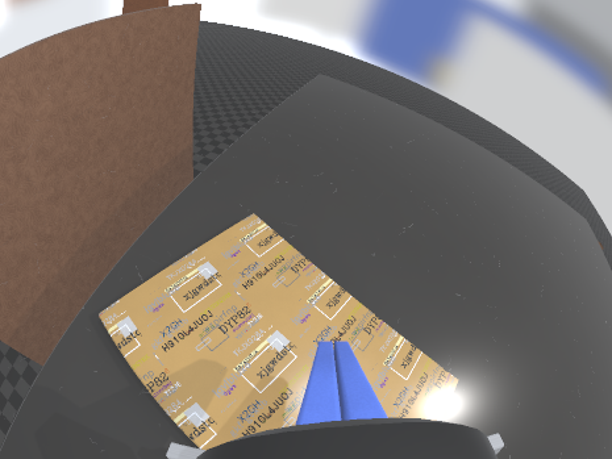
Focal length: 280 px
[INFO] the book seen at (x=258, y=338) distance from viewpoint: 6.5 in
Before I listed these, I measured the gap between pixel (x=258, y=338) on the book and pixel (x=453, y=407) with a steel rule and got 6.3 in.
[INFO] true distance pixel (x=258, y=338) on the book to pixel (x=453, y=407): 6.3 in
